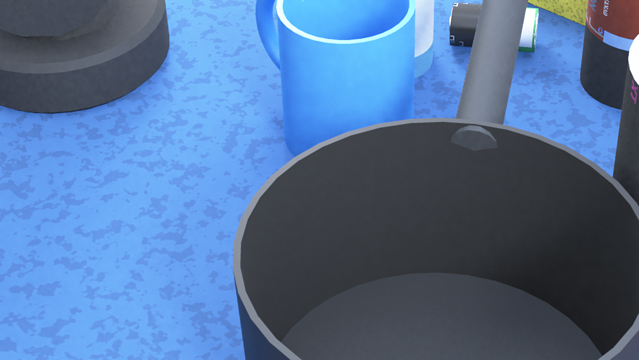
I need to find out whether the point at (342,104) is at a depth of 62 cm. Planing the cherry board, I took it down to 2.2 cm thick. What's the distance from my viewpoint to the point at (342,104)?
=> 71.6 cm or so.
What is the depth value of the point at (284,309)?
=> Roughly 64.2 cm.
